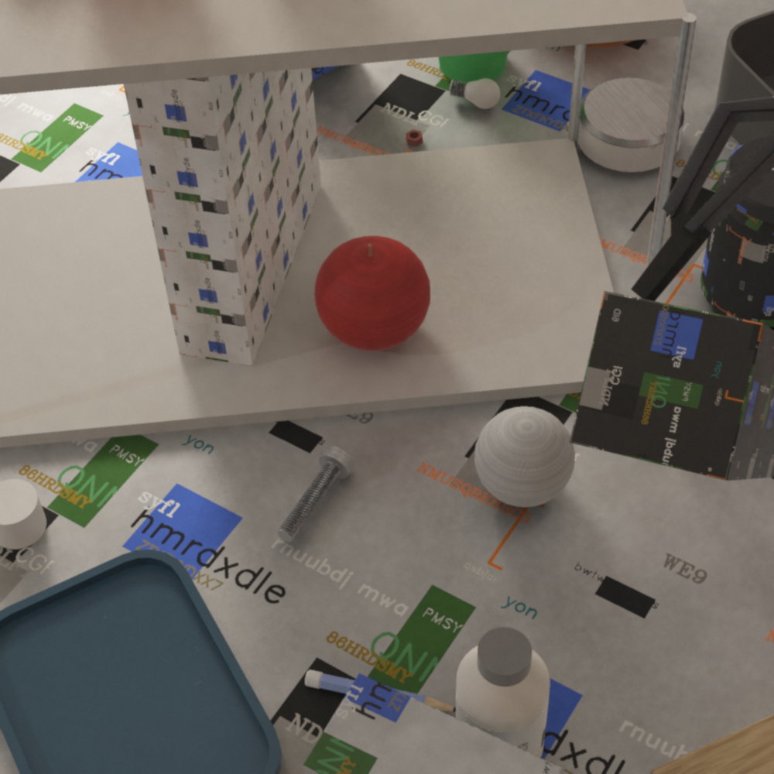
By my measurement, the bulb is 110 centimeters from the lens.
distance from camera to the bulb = 110 centimeters
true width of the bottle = 4.4 centimeters
